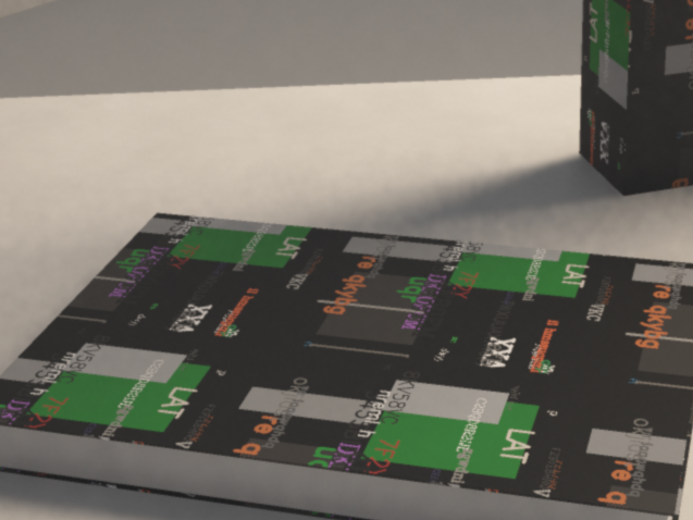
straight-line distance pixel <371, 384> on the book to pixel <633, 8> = 0.23 m
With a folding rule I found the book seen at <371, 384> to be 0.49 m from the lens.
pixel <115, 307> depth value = 0.55 m
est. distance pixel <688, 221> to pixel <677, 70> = 0.07 m
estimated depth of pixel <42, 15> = 4.01 m
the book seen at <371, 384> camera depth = 0.49 m
